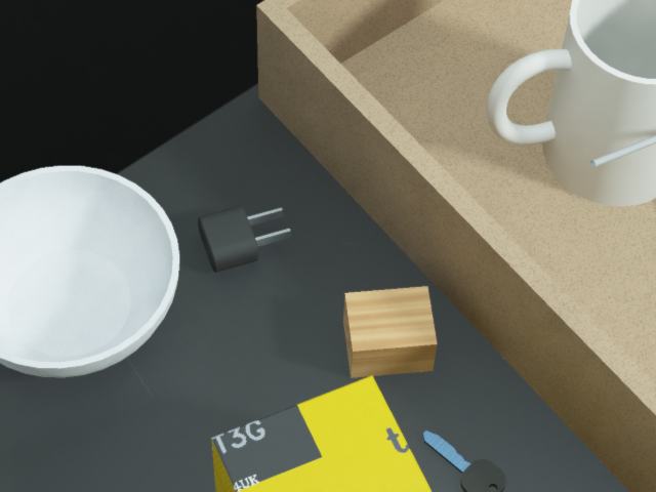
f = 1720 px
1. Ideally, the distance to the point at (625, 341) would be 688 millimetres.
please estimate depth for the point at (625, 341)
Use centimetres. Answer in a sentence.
The point at (625, 341) sits 82.5 centimetres from the camera.
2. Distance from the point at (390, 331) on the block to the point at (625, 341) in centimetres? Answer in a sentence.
The vector from the point at (390, 331) on the block to the point at (625, 341) has a length of 11.7 centimetres.
